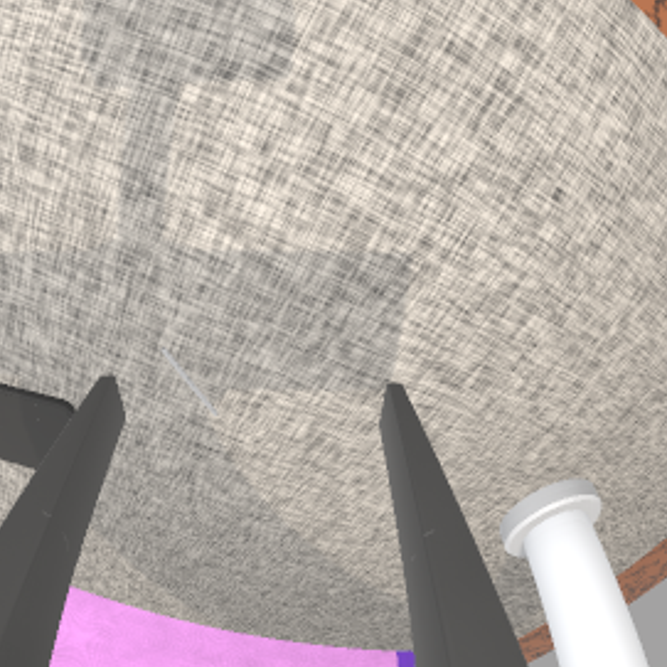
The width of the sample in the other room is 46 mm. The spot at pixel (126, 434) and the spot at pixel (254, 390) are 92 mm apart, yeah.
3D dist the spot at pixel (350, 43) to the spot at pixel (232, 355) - 160 mm
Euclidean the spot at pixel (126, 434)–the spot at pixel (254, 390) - 92 mm
